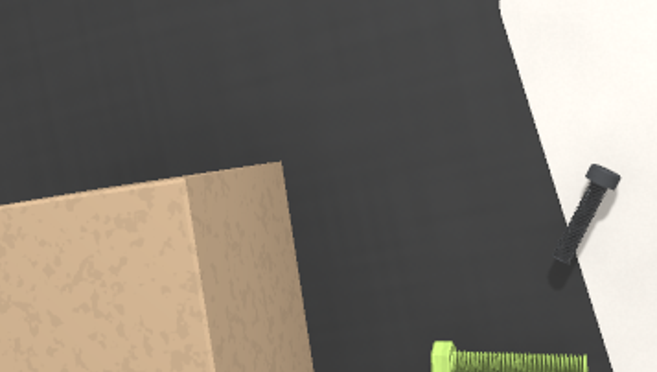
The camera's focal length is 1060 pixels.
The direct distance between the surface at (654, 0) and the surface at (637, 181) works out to 0.044m.
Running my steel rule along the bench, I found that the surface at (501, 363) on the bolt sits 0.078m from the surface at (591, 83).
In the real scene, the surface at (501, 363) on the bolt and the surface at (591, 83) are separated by 0.078m, point to point.
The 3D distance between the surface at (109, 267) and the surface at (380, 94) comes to 0.094m.
